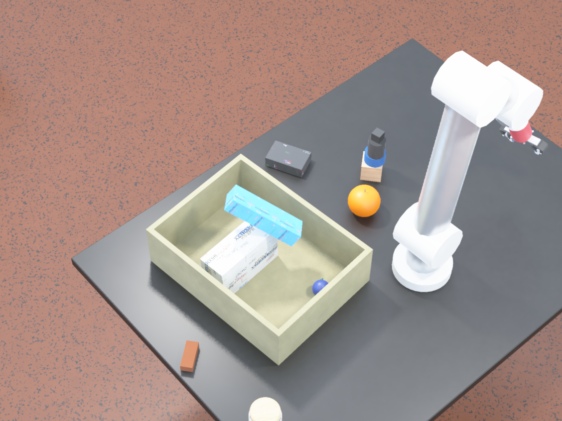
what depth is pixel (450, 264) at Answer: The camera is separated from pixel (450, 264) by 2.48 m.
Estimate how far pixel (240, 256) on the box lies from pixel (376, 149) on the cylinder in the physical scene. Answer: In the real scene, pixel (376, 149) on the cylinder and pixel (240, 256) on the box are separated by 0.43 m, point to point.
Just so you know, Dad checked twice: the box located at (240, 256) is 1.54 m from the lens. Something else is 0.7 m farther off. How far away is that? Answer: That comes to 2.24 m.
